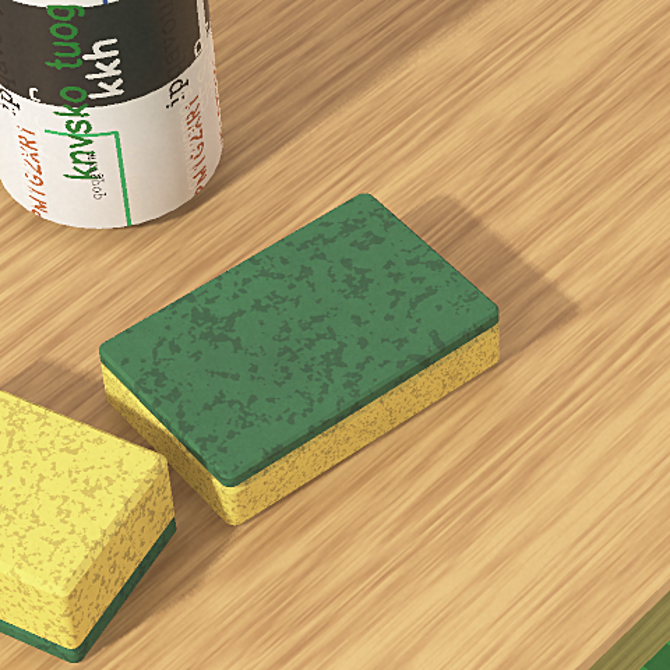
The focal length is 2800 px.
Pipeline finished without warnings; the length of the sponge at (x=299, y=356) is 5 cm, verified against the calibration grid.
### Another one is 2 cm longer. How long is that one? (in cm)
7 cm

